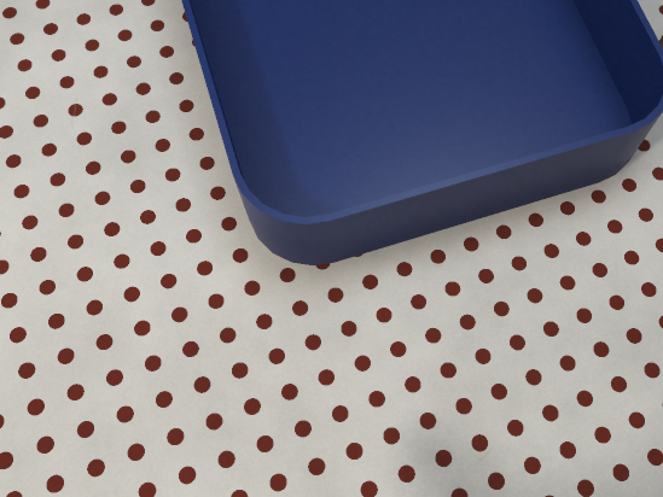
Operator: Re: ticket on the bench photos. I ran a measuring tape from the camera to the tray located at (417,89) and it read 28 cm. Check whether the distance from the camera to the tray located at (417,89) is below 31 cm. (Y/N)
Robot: Y.
